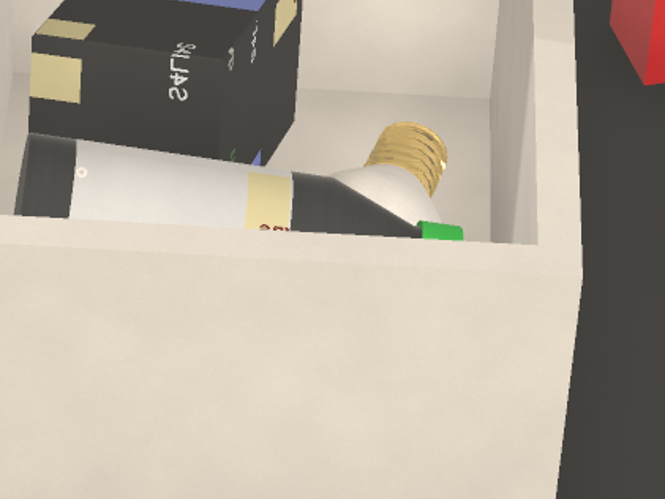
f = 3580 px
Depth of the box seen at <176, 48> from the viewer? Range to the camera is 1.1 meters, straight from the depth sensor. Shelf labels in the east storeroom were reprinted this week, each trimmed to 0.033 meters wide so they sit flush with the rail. 1.1 meters
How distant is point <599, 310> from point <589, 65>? about 0.131 meters
